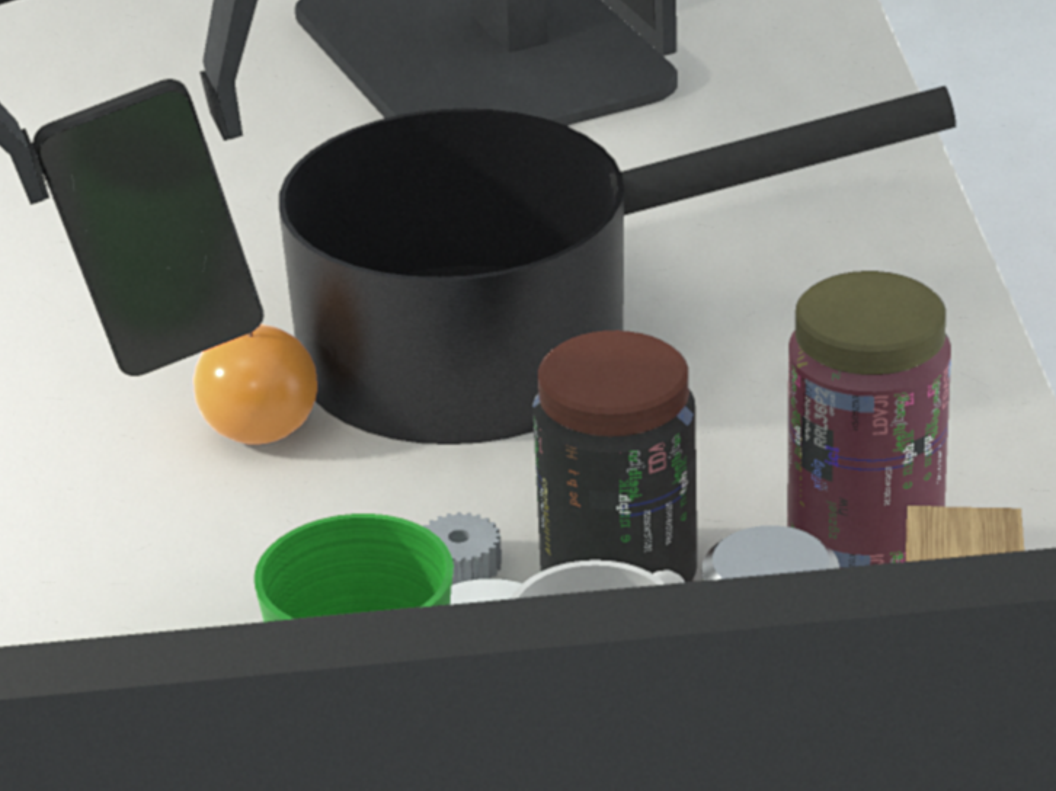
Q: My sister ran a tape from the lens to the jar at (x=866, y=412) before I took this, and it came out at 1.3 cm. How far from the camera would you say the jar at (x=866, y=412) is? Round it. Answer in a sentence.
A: I think there's been a mix-up: it looks like 1.3 metres, not 1.3 cm.
